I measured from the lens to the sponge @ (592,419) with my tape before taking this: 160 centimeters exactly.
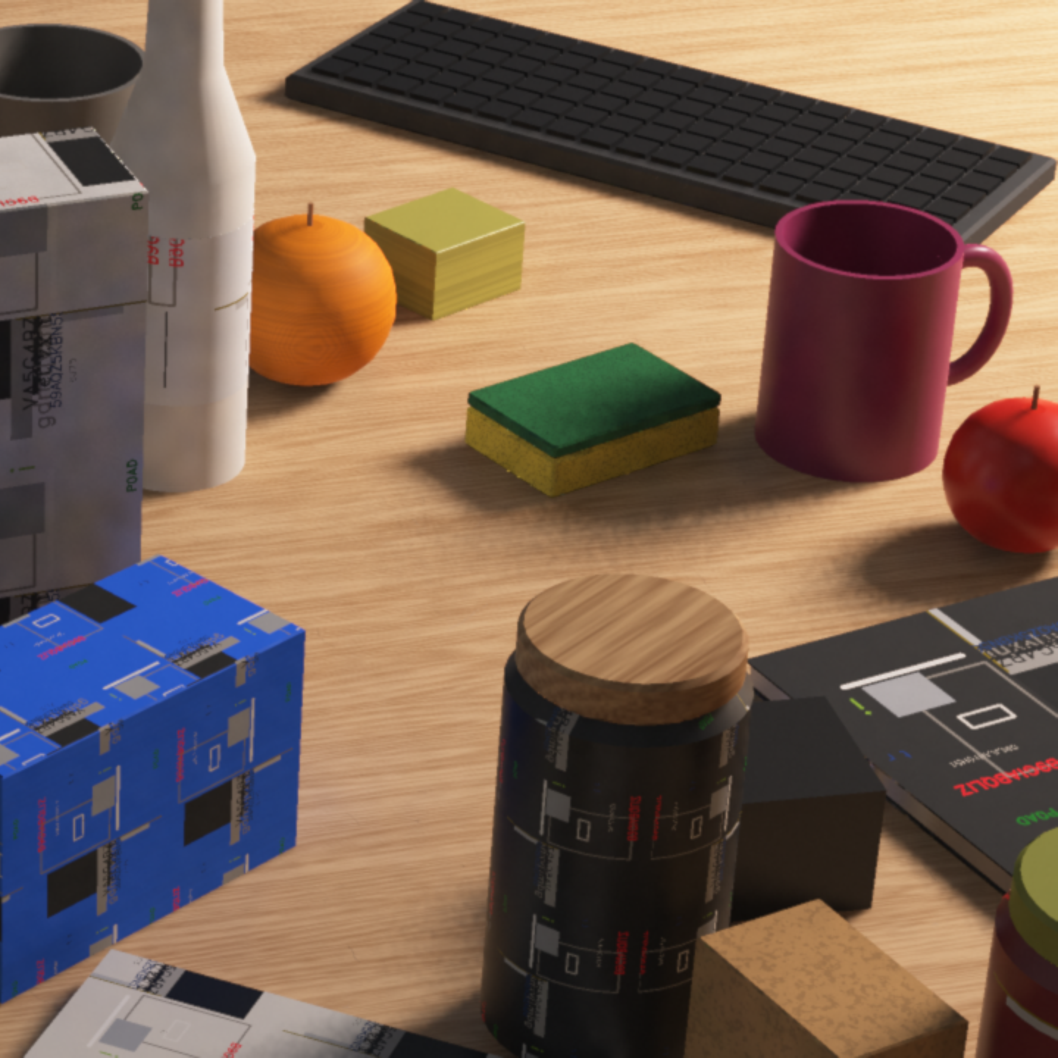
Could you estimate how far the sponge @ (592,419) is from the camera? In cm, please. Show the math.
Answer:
Depth ≈ 160.0 cm, as given
So the depth is 160.0 cm.
